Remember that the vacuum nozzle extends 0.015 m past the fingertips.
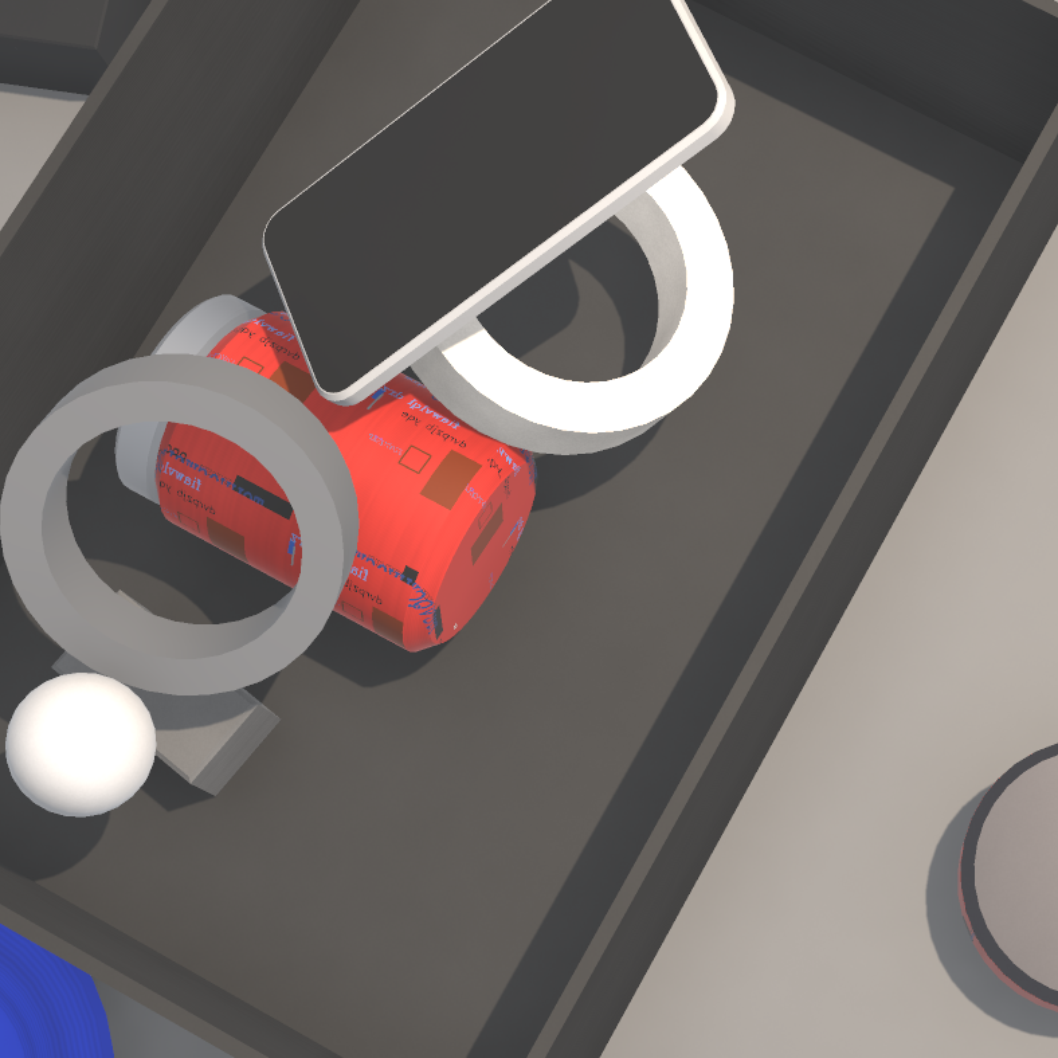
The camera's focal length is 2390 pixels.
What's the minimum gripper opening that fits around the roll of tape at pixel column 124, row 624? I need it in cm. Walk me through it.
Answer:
Depth ≈ 69.9 cm
Edges: (22, 445), (336, 601)
Size in the image = √((336 − 22)² + (601 − 445)²) = 351 px
Actual size = depth × size in the image / focal length = 69.9 × 351 / 2390 = 10.3 cm
